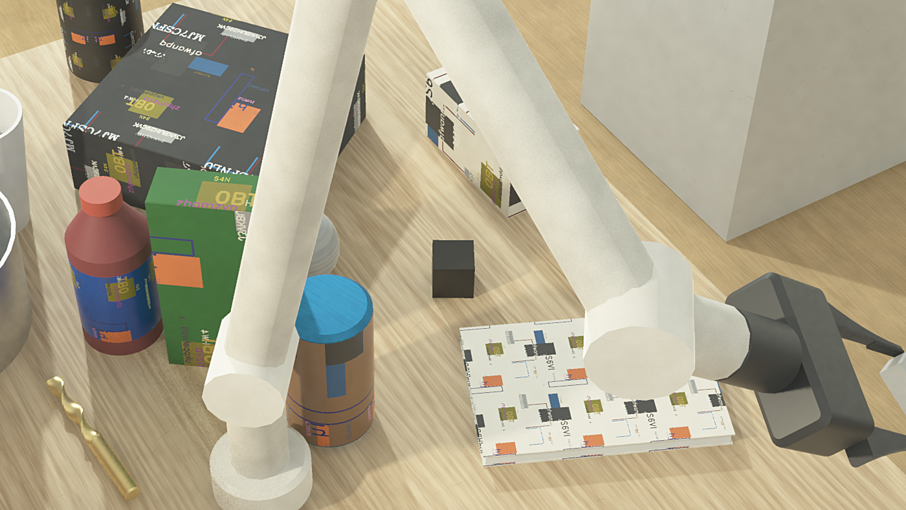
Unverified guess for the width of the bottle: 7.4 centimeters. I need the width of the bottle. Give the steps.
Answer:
Distance from the camera ~ 119.1 cm
Edge pixels: (70, 272), (153, 259)
Apparent size = sqrt((153 - 70)**2 + (272 - 259)**2) = 84 px
Focal length ~ 1600 px
Actual size = distance from the camera * apparent size / focal length = 119.1 * 84 / 1600 = 6.3 cm
